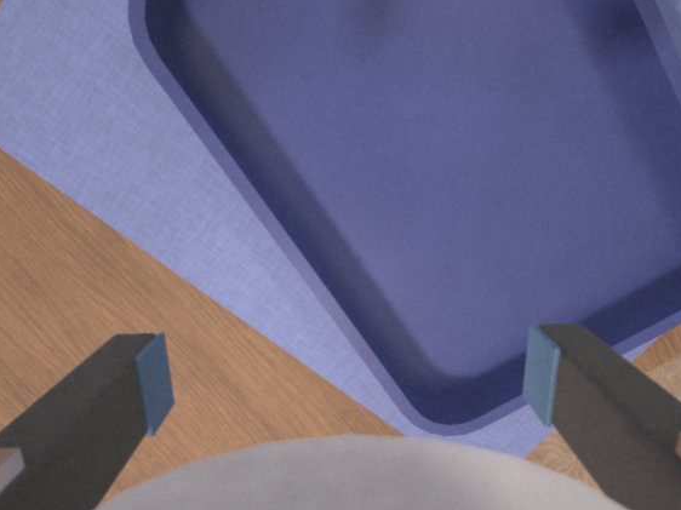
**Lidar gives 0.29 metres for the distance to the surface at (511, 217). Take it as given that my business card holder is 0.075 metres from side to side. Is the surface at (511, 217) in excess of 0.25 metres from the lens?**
Yes

